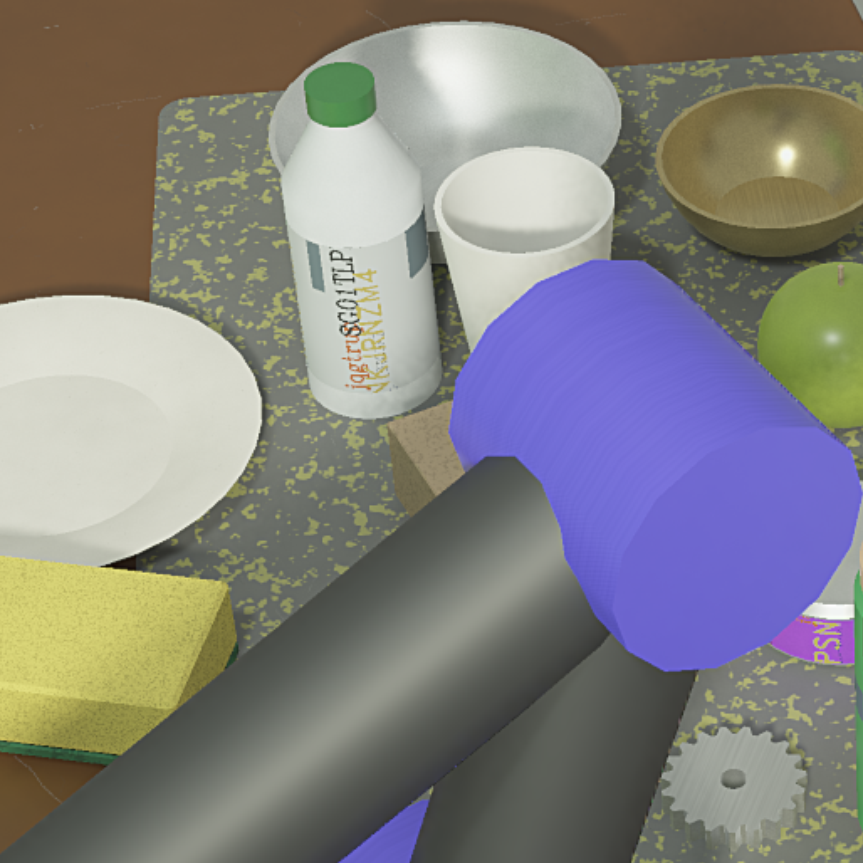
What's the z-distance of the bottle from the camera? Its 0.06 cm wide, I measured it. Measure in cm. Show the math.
0.06 cm can't be right, so I'll go by the picture.
True size ~ 5.8 cm
Edges: (291, 249), (424, 231)
Size in pixels = sqrt((424 - 291)**2 + (249 - 231)**2) = 134 px
Focal length ~ 3730 px
Depth = focal length * true size / size in pixels = 3730 * 5.8 / 134 = 161.4 cm
